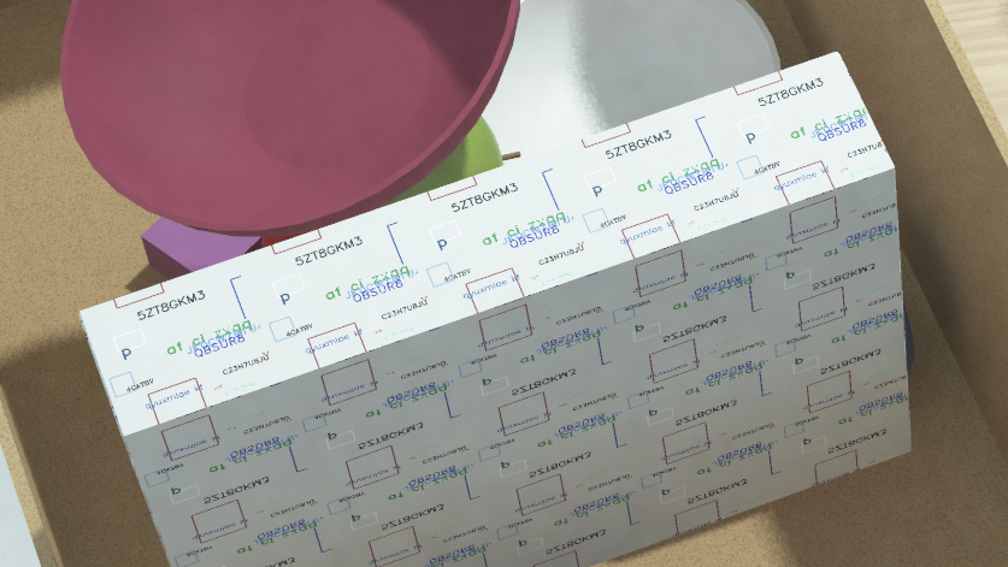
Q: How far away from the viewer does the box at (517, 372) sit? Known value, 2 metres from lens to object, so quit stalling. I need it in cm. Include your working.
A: Distance = 200.0 cm (as stated)
So the depth is 200.0 cm.
